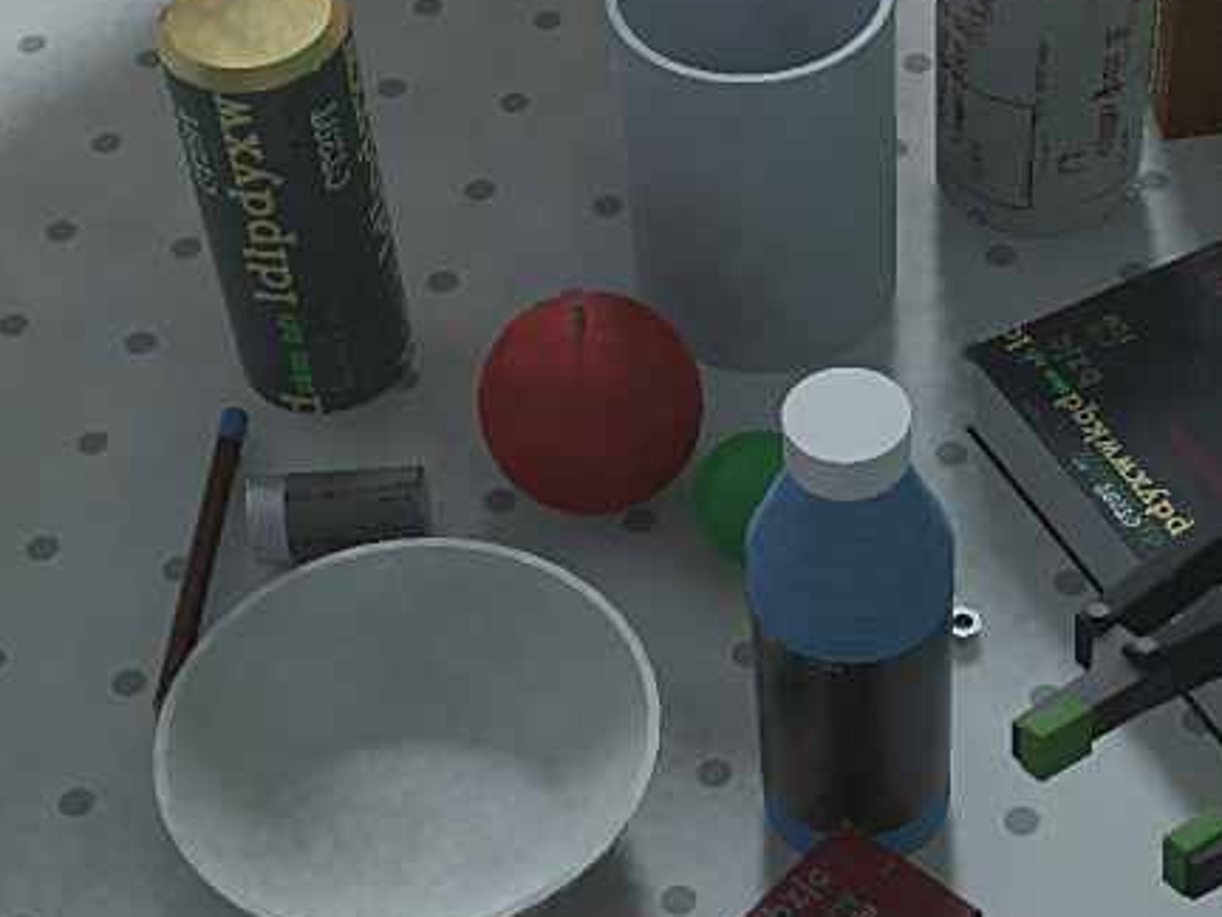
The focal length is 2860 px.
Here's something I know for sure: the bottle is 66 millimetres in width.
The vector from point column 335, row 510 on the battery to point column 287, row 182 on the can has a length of 125 millimetres.
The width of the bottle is 66 millimetres.
